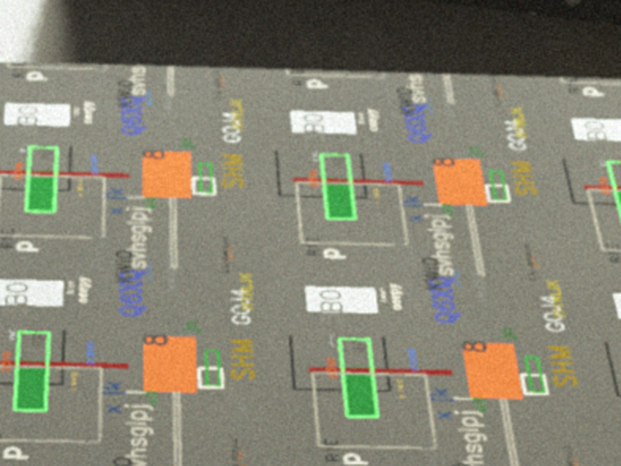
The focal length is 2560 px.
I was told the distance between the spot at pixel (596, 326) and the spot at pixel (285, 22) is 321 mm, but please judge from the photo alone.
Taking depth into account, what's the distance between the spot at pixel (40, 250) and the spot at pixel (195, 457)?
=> roughly 60 mm
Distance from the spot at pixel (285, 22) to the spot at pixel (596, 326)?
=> Somewhere around 137 mm.
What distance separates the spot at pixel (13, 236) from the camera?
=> It's roughly 456 mm from the lens.
